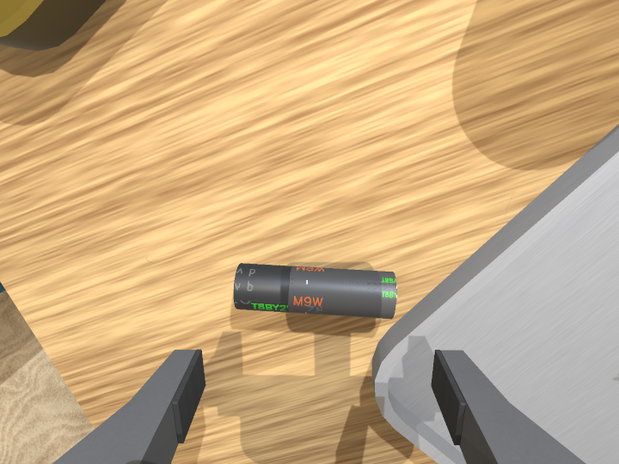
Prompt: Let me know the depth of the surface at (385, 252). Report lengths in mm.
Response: 184 millimeters

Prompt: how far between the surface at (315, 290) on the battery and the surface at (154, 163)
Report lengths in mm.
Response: 91 millimeters

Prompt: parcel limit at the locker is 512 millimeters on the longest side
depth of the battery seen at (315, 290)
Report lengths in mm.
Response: 170 millimeters

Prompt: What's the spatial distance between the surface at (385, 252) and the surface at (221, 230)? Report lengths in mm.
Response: 77 millimeters

